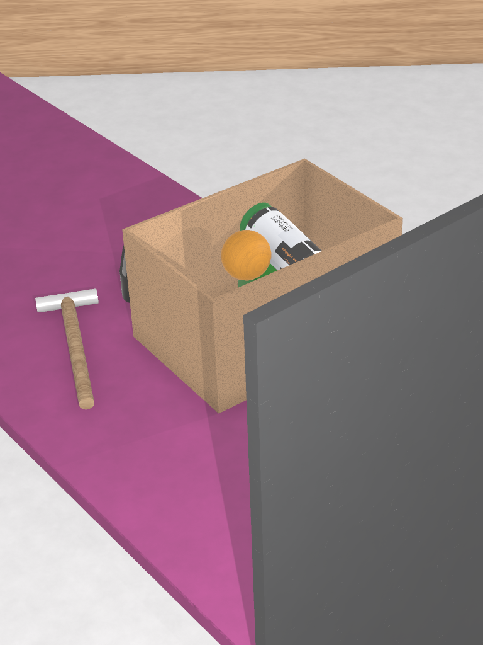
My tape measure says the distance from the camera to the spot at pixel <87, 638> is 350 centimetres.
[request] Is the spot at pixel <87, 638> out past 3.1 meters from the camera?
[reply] Yes.
